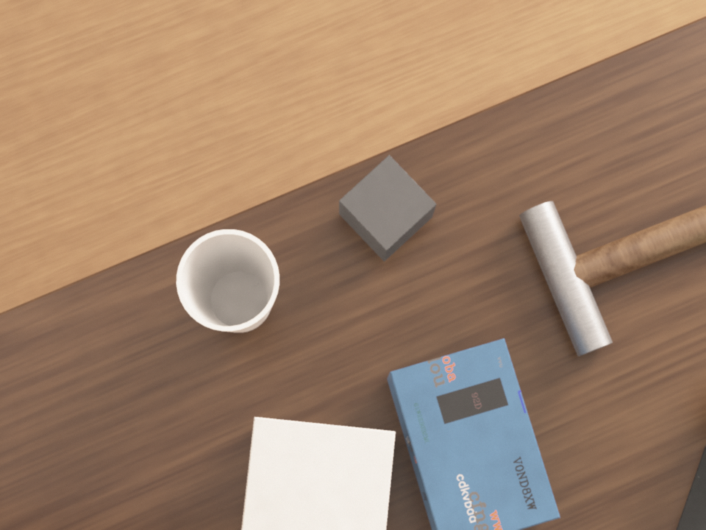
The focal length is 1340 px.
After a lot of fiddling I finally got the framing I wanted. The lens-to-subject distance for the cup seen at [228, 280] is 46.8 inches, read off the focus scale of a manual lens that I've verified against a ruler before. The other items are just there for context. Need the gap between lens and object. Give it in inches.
46.8

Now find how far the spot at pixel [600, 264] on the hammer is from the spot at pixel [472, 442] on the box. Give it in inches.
7.9

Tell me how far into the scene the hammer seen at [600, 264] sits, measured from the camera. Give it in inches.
45.9

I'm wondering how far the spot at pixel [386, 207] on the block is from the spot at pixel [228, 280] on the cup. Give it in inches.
6.2

